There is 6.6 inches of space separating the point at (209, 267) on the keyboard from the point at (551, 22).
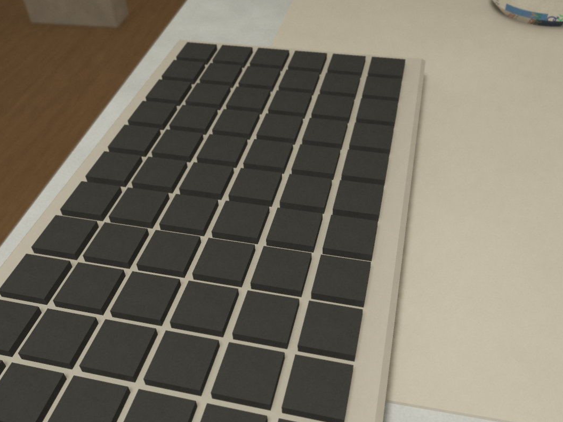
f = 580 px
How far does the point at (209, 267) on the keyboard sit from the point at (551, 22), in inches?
6.6 inches
